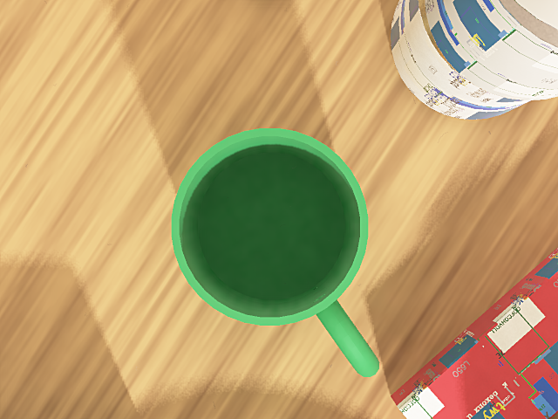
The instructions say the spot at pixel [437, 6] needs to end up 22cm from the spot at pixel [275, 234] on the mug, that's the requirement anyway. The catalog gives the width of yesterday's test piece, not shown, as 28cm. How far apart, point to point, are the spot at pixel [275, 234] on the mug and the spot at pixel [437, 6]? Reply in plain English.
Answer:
As the crow flies, the spot at pixel [275, 234] on the mug to the spot at pixel [437, 6] is 16.5cm.
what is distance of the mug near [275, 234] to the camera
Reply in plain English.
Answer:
The mug near [275, 234] is at a depth of 51.2cm.
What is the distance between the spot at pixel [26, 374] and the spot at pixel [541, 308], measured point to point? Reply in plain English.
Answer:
A string stretched from the spot at pixel [26, 374] to the spot at pixel [541, 308] would measure 23.1cm.
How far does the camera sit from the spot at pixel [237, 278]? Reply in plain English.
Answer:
The spot at pixel [237, 278] sits 51.2cm from the camera.
